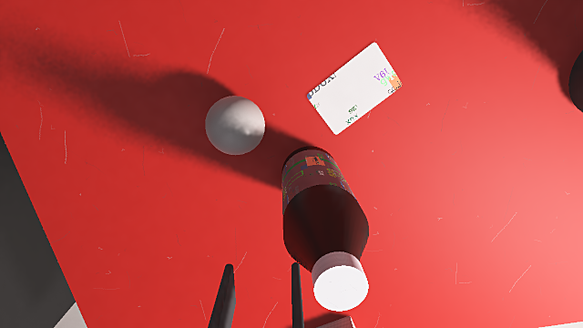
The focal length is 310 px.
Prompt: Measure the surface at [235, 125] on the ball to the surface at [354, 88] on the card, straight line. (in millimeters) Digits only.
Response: 132

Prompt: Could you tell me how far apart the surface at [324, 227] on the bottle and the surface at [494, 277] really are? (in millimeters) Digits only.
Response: 336

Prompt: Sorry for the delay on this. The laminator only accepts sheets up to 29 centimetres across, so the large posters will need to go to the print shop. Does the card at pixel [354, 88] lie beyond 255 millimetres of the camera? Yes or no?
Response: yes

